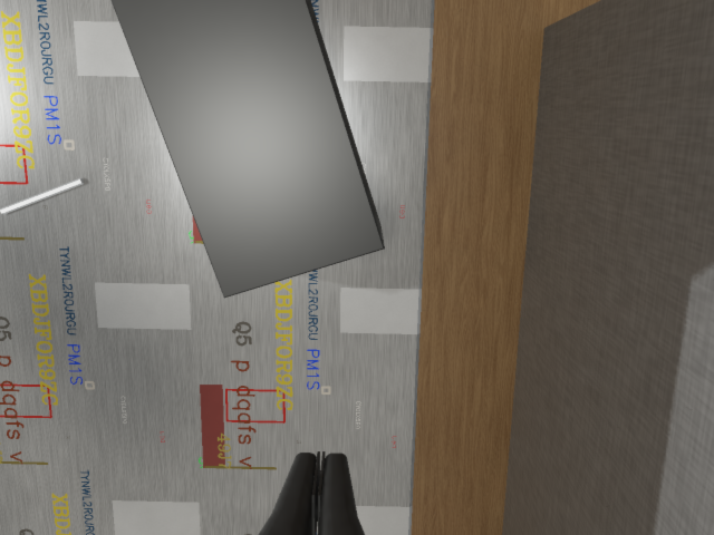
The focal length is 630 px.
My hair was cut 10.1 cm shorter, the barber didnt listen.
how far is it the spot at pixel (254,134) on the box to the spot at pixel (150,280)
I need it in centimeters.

13.9

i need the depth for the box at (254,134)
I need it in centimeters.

29.7

